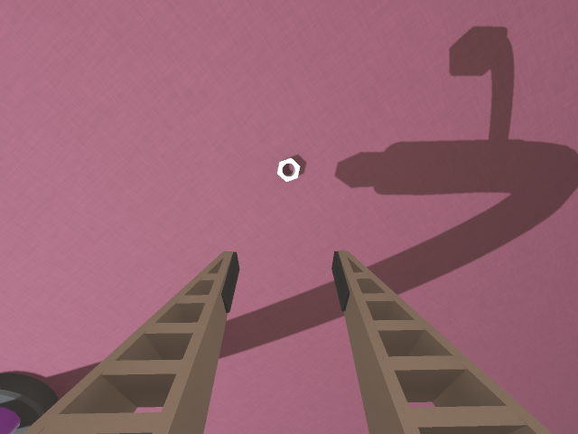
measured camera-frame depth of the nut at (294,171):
20.4 centimeters.
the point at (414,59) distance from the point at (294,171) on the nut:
14.4 centimeters.
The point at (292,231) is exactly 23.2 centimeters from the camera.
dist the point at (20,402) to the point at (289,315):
31.3 centimeters.
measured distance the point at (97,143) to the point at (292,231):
19.2 centimeters.
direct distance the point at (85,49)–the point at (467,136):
34.4 centimeters.
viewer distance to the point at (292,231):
23.2 centimeters.
